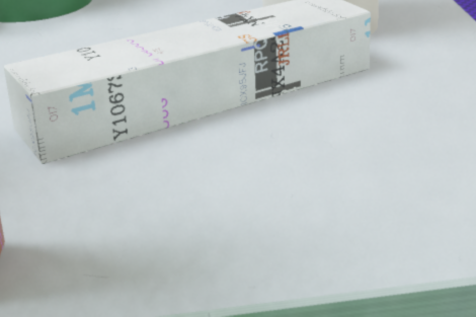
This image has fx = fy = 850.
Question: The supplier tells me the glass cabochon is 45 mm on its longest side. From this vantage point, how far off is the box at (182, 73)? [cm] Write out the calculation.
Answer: Actual size ~ 19.5 cm
Edge pixels: (12, 117), (369, 36)
Size in the image = sqrt((369 - 12)**2 + (117 - 36)**2) = 366 px
Distance from the camera = focal length * actual size / size in the image = 850 * 19.5 / 366 = 45.3 cm
